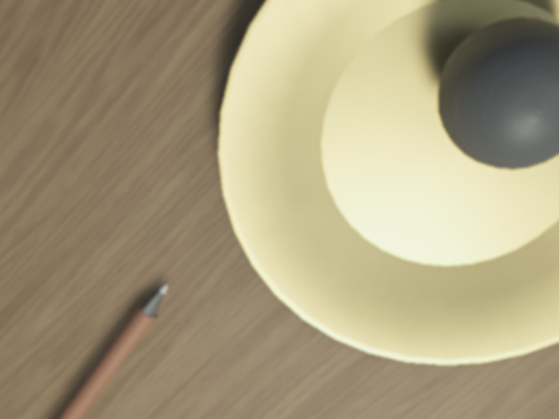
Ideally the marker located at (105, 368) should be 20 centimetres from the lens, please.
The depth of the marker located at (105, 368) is 42.9 centimetres.
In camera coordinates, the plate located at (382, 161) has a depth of 39.5 centimetres.
